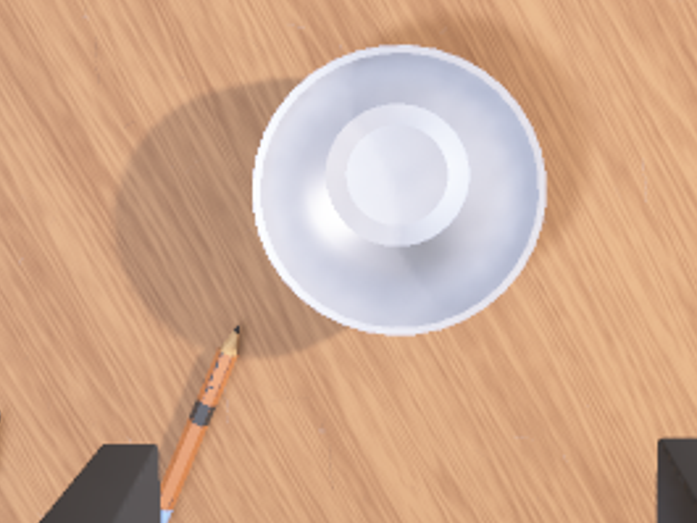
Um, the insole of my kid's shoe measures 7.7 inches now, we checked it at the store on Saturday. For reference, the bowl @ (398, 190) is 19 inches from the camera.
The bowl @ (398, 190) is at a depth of 19 inches.
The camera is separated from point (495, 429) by 20.3 inches.
